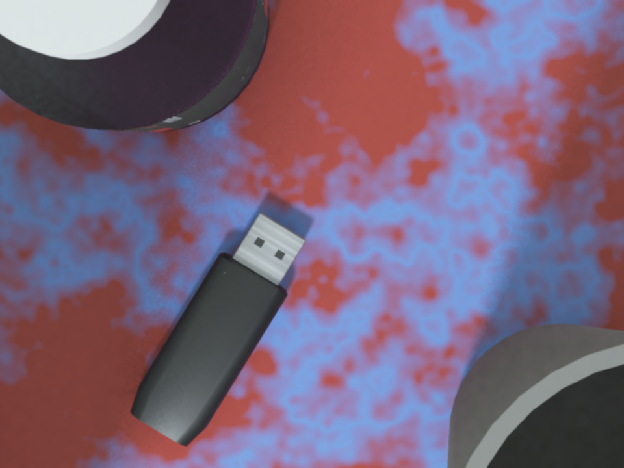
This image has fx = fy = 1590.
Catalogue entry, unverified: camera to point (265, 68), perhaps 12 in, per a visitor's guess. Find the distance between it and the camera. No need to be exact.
Somewhere near 14 in.
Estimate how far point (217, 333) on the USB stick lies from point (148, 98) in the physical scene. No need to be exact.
The distance is about 4 in.
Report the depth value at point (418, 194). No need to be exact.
Around 14 in.
